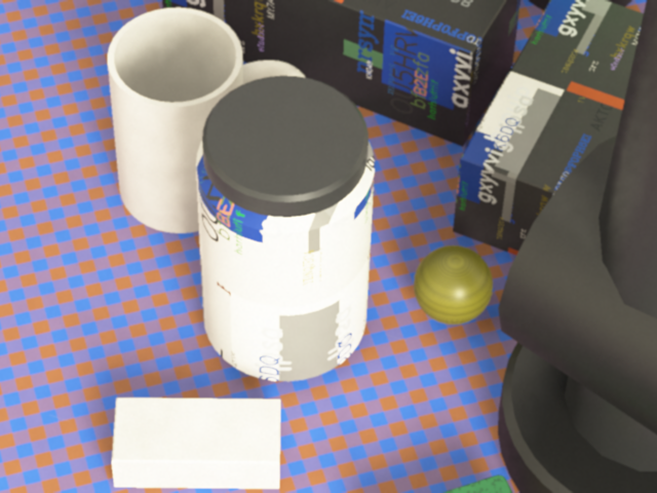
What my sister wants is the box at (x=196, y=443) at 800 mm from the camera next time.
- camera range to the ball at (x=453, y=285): 1052 mm
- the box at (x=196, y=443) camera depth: 1008 mm
